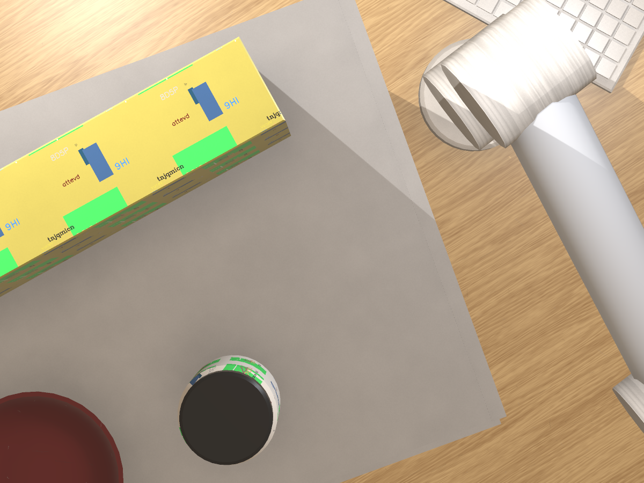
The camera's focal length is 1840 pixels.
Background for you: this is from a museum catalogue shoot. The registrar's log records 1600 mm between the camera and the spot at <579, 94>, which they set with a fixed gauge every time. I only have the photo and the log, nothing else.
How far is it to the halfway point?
800 mm.
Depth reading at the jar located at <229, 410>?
960 mm.
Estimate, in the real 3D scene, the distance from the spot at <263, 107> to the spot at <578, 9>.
758 mm.
